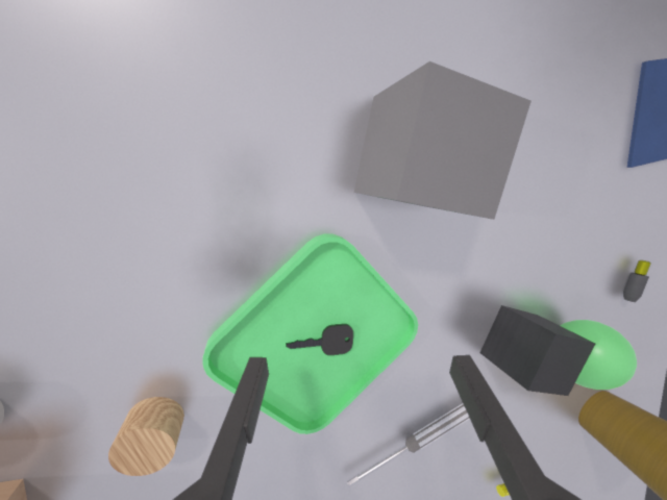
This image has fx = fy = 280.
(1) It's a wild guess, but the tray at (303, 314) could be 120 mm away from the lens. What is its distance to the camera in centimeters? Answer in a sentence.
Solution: That's 19 cm.
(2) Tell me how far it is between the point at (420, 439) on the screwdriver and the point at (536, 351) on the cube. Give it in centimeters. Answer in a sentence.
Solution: It's about 12 cm.
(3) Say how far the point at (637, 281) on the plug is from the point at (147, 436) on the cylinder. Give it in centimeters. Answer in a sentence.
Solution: I get 41.7 cm.
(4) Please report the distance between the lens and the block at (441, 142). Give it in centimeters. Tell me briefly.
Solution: 12.7 cm or so.
